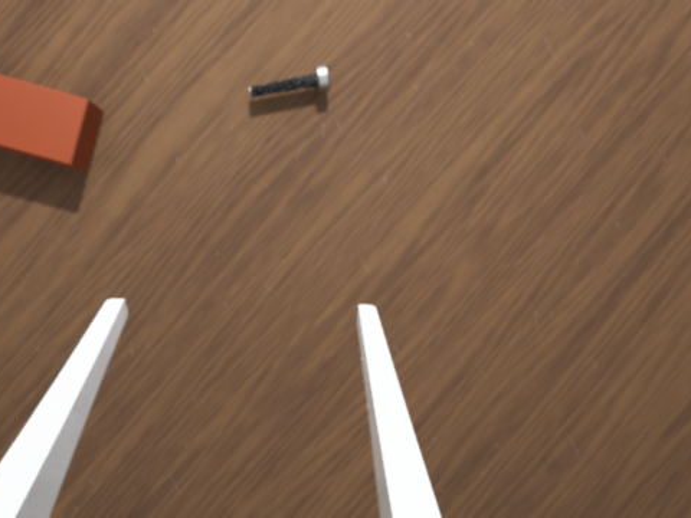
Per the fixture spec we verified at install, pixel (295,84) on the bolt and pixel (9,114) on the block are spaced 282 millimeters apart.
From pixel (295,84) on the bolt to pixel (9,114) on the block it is 282 millimeters.
